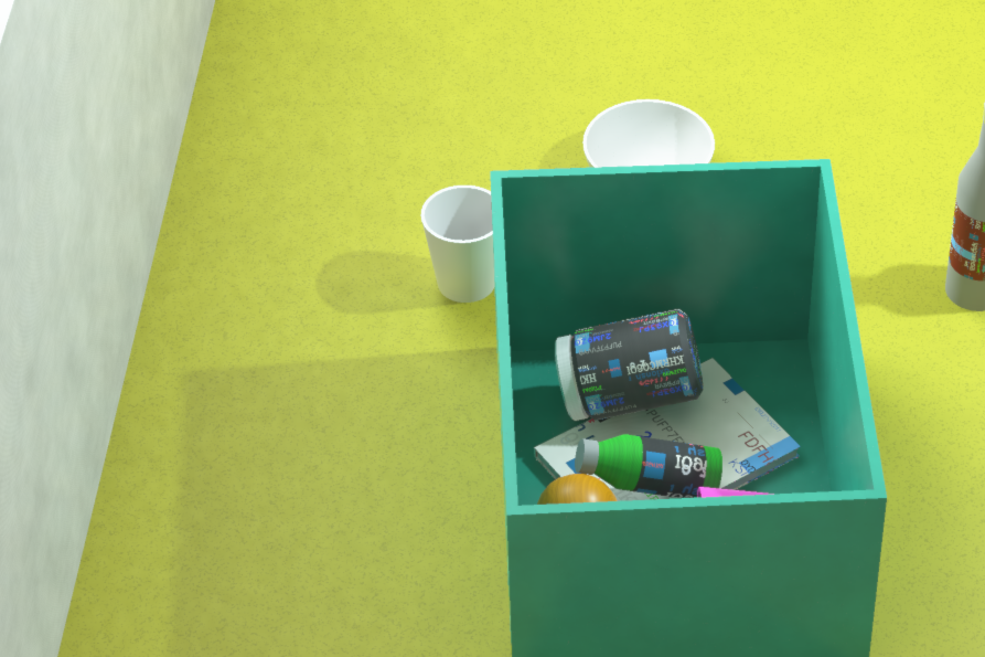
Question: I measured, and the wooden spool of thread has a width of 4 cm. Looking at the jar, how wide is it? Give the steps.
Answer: Depth: about 254.2 cm
Opposite edges: (619, 322), (637, 411)
Apparent size = sqrt((637 - 619)^2 + (411 - 322)^2) = 91 px
Focal length: about 2860 px
Actual size = depth * apparent size / focal length = 254.2 * 91 / 2860 = 8.1 cm
